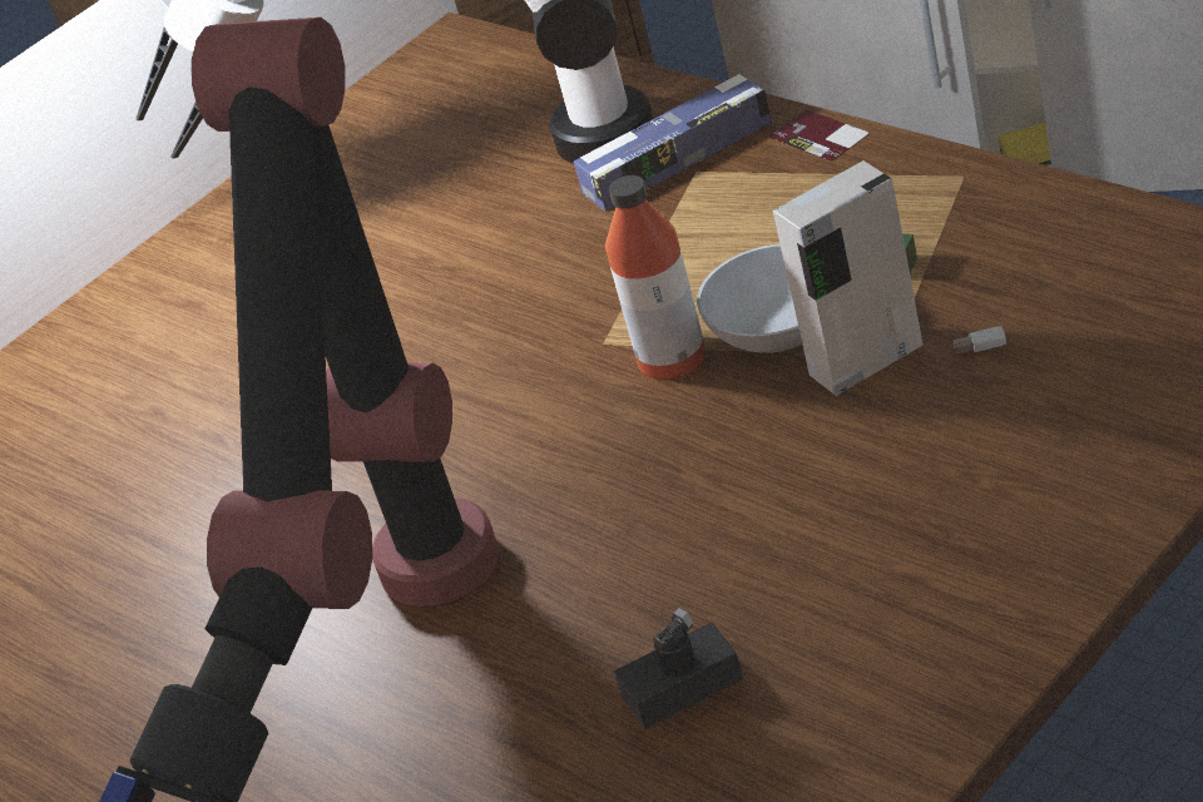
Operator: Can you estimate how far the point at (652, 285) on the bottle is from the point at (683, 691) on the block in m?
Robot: That's roughly 0.41 metres.
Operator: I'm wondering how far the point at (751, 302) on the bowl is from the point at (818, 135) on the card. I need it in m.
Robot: Roughly 0.27 metres in a straight line.
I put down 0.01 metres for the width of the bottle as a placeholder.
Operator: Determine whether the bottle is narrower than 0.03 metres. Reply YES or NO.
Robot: NO.
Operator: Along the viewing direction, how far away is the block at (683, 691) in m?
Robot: Approximately 1.82 metres.
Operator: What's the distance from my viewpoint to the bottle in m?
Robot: It's about 2.09 metres away.
